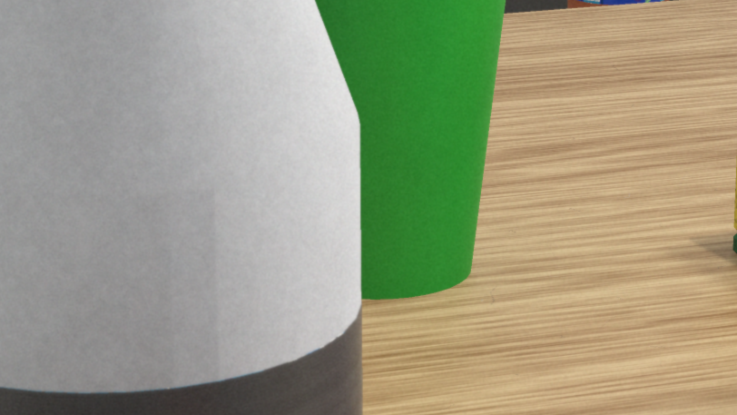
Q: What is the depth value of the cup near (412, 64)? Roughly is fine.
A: 60 centimetres
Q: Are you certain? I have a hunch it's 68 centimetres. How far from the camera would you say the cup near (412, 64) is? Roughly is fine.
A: 60 centimetres
